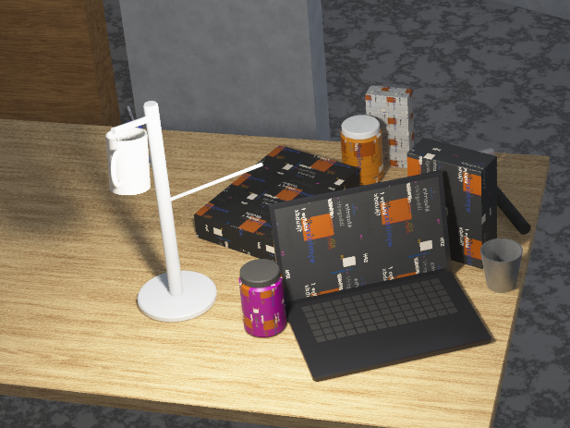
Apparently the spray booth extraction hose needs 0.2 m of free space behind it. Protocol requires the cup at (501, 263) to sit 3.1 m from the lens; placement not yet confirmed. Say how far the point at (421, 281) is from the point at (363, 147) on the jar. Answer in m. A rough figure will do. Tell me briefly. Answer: Close to 0.4 m.
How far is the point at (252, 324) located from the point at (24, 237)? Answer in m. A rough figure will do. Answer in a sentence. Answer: It's about 0.6 m.
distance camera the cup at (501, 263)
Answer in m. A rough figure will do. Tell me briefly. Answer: Close to 2.8 m.
